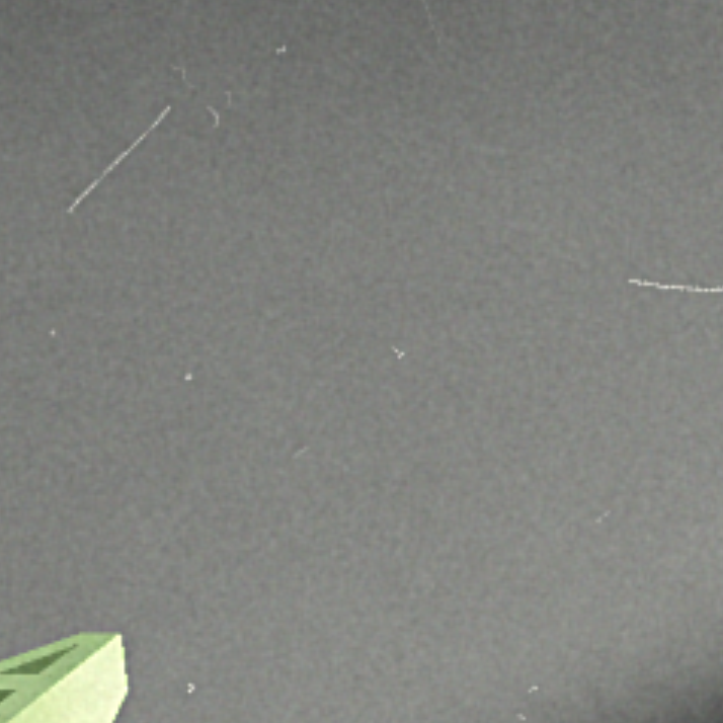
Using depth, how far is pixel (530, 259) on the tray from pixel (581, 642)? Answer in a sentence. From pixel (530, 259) on the tray to pixel (581, 642) it is 0.066 m.
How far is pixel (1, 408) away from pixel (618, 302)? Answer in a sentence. Going straight from pixel (1, 408) to pixel (618, 302) covers 0.106 m.
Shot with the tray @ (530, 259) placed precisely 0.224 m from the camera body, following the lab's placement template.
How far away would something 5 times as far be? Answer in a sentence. That would be 1.12 m.
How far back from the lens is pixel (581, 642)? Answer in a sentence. In camera coordinates, pixel (581, 642) has a depth of 0.215 m.
